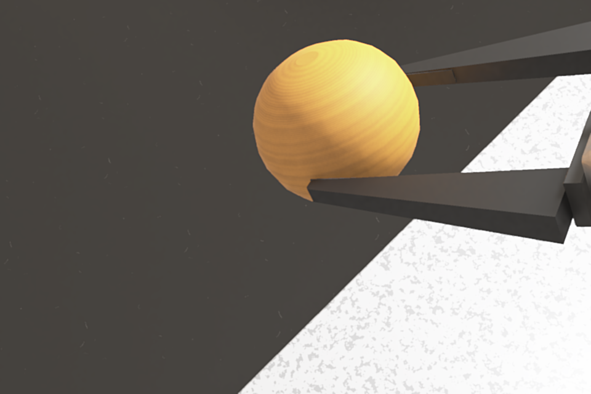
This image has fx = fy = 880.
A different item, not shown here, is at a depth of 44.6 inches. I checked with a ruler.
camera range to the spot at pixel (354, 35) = 81.2 inches.
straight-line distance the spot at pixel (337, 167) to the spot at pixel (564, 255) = 17.1 inches.
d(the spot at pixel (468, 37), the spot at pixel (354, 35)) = 10.4 inches.
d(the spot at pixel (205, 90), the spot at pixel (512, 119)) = 27.6 inches.
